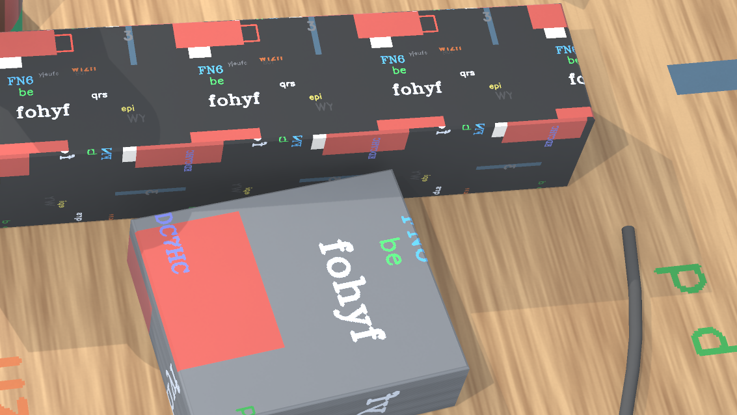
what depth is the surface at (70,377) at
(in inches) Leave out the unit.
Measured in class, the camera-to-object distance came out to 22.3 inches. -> 22.3
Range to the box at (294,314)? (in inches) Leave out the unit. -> 22
